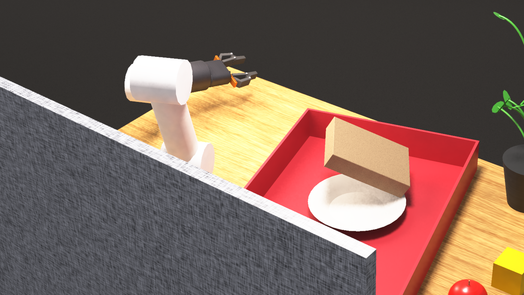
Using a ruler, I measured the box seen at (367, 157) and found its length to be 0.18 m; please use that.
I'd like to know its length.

0.18 m

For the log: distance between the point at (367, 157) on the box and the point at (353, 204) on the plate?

Around 0.1 m

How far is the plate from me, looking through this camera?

Around 1.9 m

